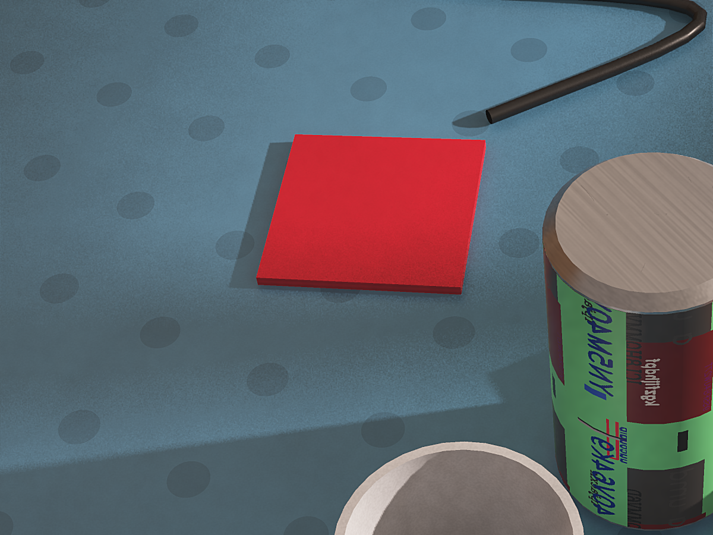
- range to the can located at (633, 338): 0.511 metres
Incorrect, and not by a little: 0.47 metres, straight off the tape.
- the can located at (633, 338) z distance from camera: 0.47 metres
